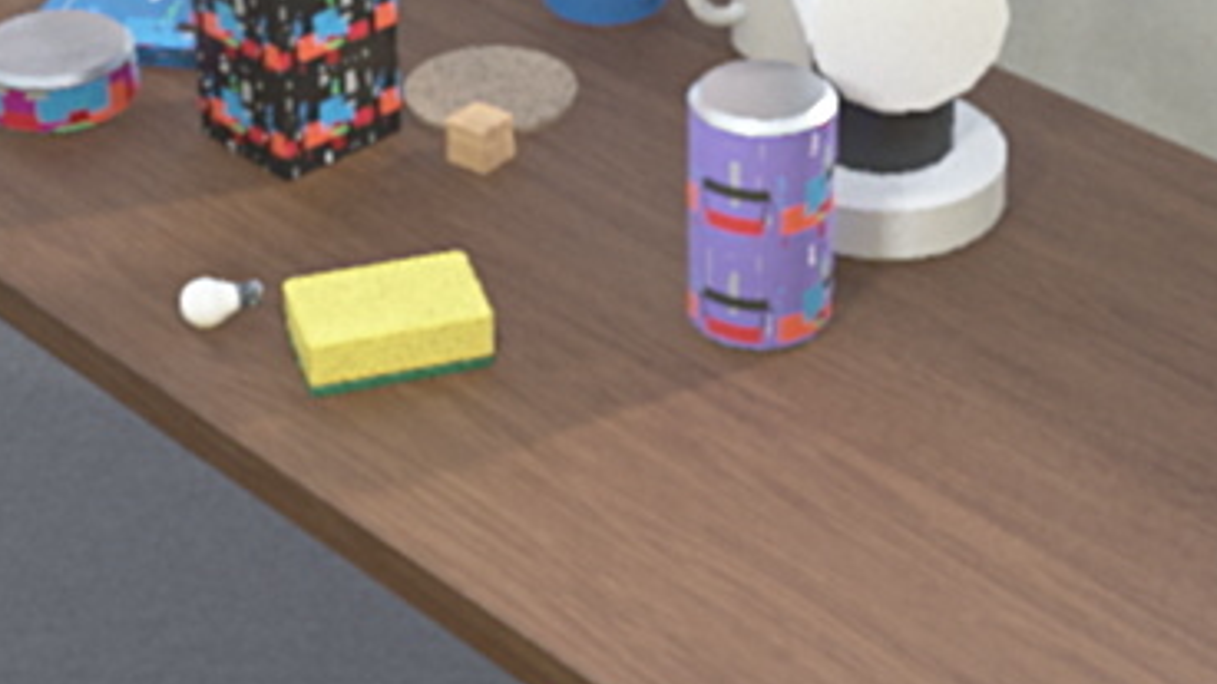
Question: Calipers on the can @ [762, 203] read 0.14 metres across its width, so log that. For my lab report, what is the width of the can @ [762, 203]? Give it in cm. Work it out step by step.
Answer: Real size = 14.0 cm (given)
Answer: 14.0 cm
